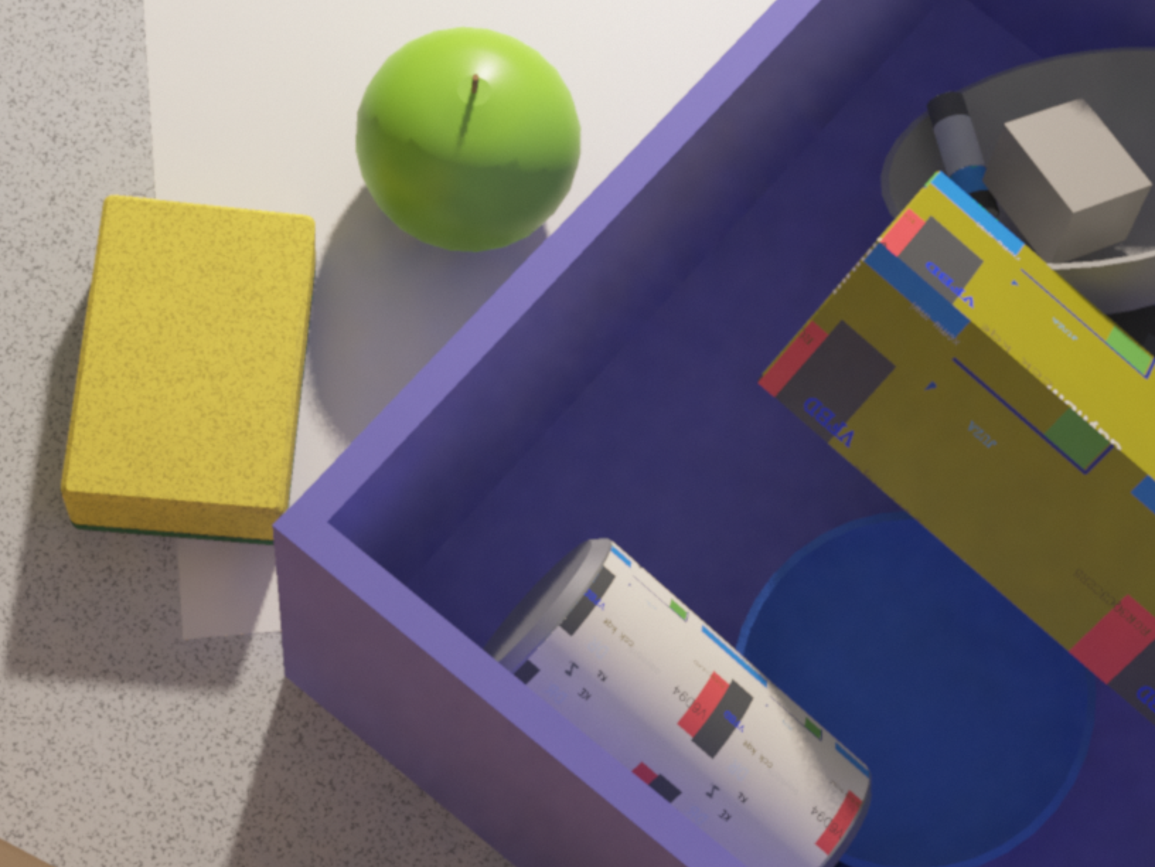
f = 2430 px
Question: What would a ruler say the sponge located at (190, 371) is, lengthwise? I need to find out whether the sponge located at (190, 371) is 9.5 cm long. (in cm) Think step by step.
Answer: Depth: about 86.0 cm
Opposite edges: (170, 536), (207, 204)
Size in pixels = sqrt((207 - 170)^2 + (536 - 204)^2) = 334 px
Actual size = depth * size in pixels / focal length = 86.0 * 334 / 2430 = 11.8 cm
